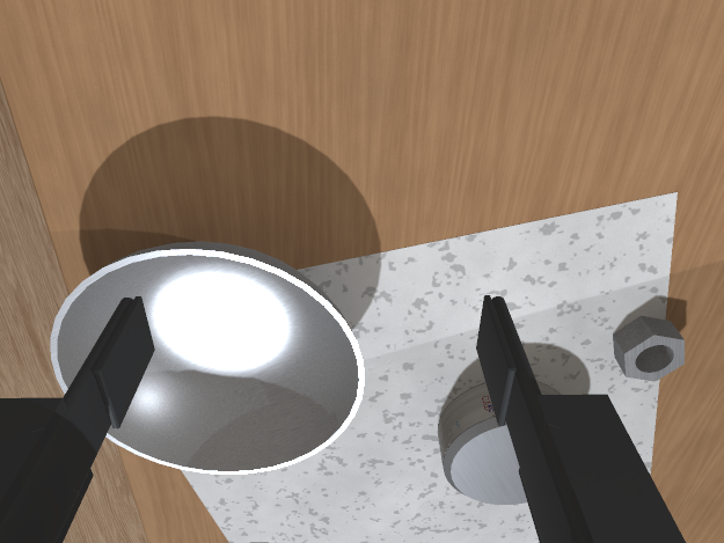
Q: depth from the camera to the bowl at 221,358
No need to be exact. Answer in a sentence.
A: The bowl at 221,358 is at a depth of 32 centimetres.
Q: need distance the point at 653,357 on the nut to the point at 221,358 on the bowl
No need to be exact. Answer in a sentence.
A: Measured in 3D, the distance from the point at 653,357 on the nut to the point at 221,358 on the bowl is 25 centimetres.
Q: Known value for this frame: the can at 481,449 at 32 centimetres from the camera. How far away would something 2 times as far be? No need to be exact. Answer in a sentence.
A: That comes to 64 centimetres.
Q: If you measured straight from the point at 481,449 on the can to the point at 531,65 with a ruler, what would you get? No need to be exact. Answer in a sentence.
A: Measured in 3D, the distance from the point at 481,449 on the can to the point at 531,65 is 21 centimetres.
